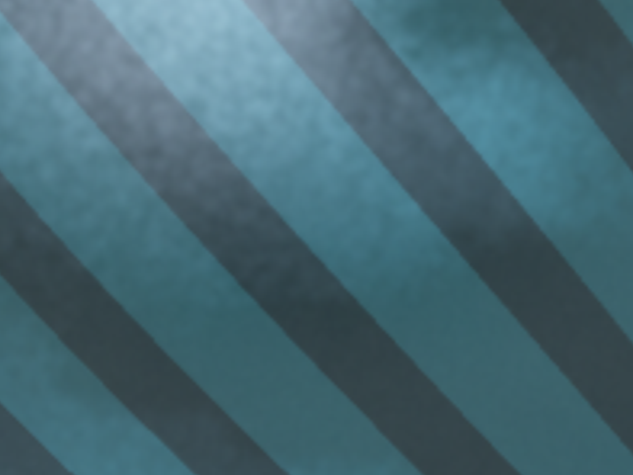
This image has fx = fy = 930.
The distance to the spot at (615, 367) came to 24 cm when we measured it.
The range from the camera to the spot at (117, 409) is 24.3 cm.
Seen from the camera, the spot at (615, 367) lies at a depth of 24 cm.
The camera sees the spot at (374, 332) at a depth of 23.7 cm.
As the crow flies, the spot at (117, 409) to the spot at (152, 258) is 4.4 cm.
